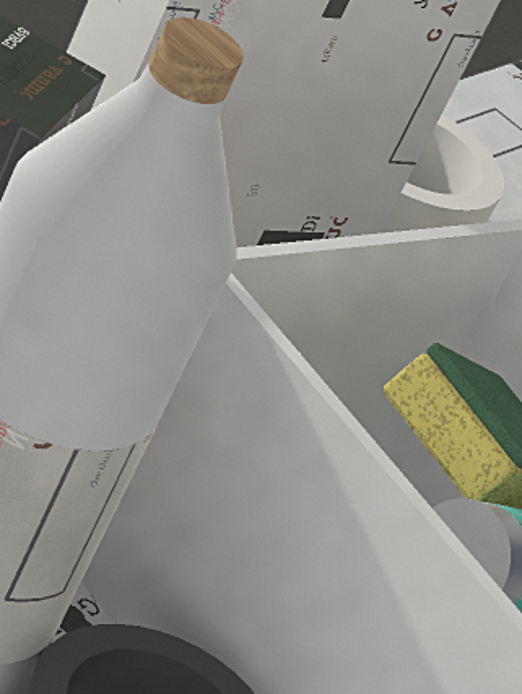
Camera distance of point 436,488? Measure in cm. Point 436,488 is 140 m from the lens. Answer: I think there's been a mix-up: it looks like 141 cm, not 140 m.
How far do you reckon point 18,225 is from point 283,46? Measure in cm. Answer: 35.1 cm.
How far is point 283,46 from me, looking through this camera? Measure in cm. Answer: 140.4 cm.
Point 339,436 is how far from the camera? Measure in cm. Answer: 117.2 cm.
